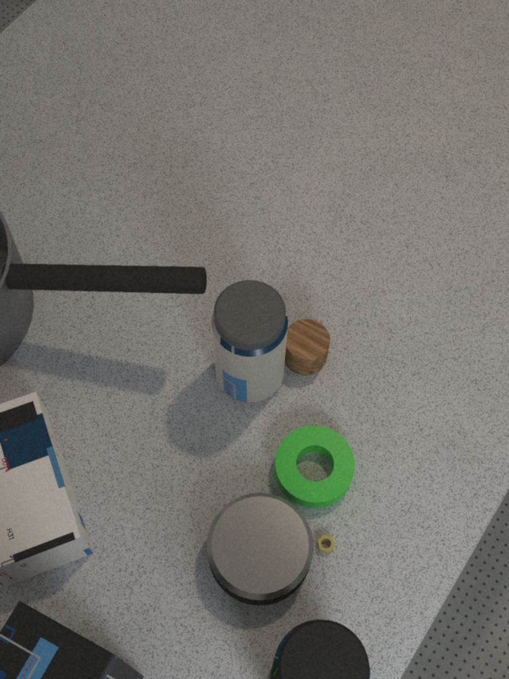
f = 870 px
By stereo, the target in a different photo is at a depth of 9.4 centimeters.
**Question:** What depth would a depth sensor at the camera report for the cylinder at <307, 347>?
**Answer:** 76.1 centimeters

